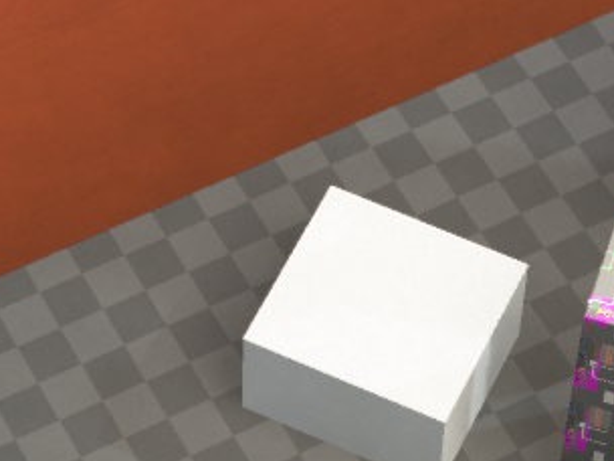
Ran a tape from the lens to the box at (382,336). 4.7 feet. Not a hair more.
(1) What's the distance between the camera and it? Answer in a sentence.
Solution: It's 4.7 feet away.
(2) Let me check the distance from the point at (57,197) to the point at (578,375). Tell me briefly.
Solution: Straight line: 2.1 feet.
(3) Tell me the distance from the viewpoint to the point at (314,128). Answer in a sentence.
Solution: The depth is 6.6 feet.
